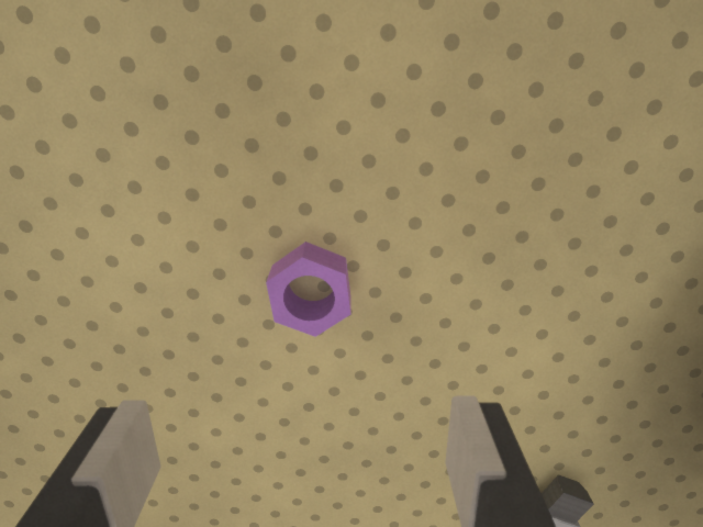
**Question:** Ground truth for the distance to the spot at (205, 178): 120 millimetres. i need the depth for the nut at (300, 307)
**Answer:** approx. 130 millimetres

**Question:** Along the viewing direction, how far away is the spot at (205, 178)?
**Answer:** 120 millimetres

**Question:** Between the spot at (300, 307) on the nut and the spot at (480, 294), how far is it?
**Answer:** approx. 51 millimetres

